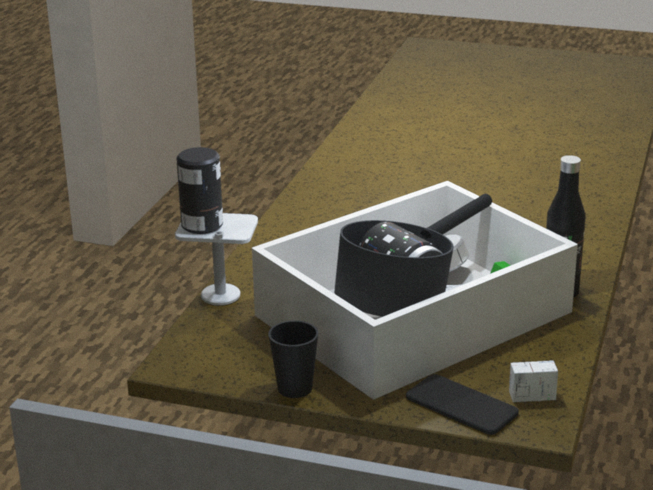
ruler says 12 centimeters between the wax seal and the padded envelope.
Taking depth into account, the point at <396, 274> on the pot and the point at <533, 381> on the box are 24 centimeters apart.
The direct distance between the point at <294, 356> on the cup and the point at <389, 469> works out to 37 centimeters.
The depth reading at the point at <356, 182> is 251 centimeters.
